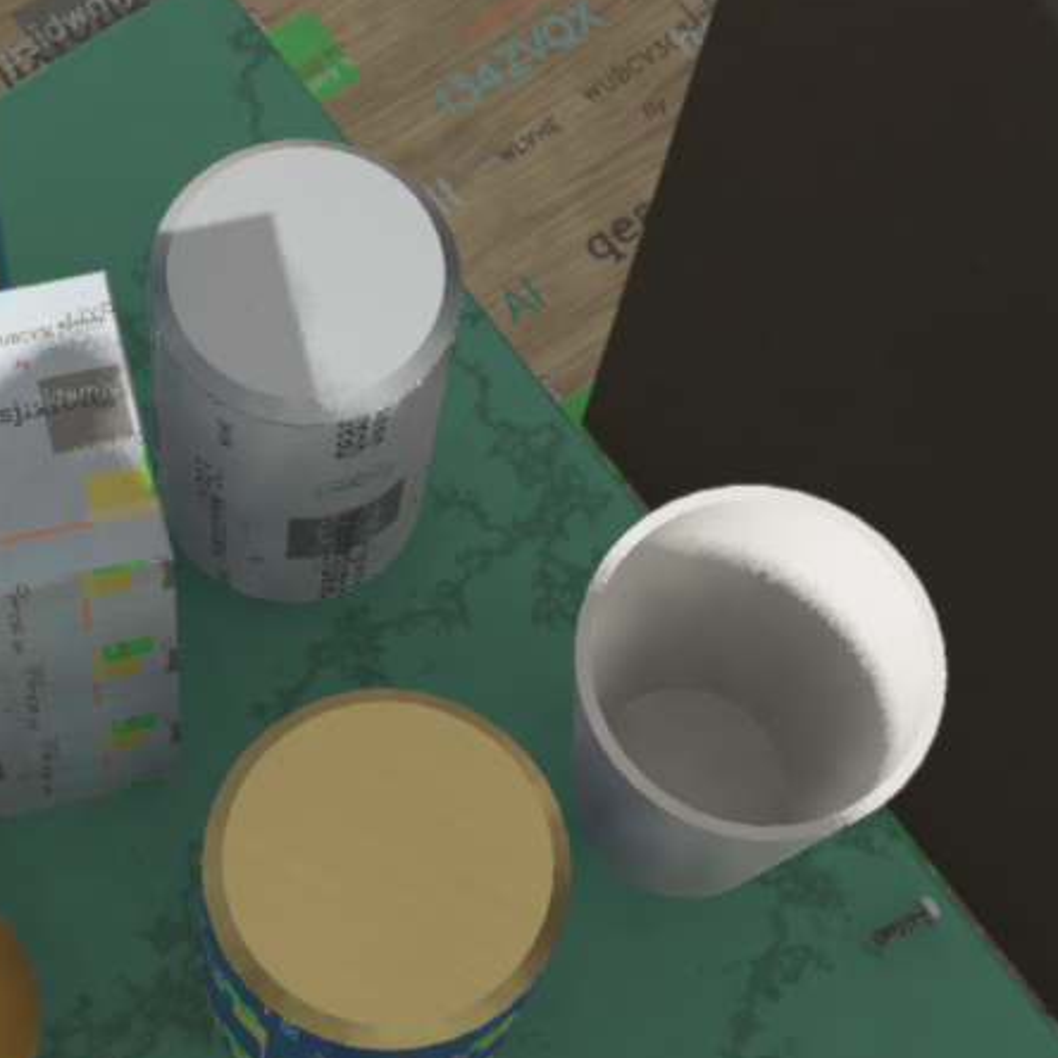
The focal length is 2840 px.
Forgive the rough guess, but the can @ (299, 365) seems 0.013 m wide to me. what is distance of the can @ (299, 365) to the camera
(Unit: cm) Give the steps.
Actual size ≈ 6.2 cm
Opposite edges: (153, 370), (446, 370)
Apparent size = 446 - 153 = 293 px
Distance from the camera = focal length * actual size / apparent size = 2840 * 6.2 / 293 = 60.1 cm
